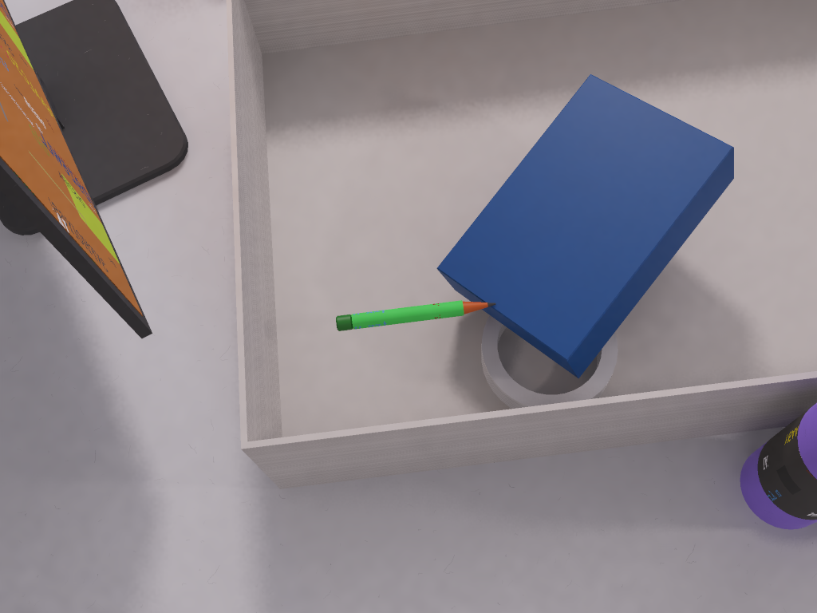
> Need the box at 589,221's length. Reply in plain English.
The longest visible dimension of the box at 589,221 is 185 millimetres.
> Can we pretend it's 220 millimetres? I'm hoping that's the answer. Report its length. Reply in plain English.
The span of the box at 589,221 along its longest direction is 185 millimetres.
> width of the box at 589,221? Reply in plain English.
For the box at 589,221, the width is 125 millimetres.
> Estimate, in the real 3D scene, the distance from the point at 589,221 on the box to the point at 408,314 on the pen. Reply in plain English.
The vector from the point at 589,221 on the box to the point at 408,314 on the pen has a length of 139 millimetres.
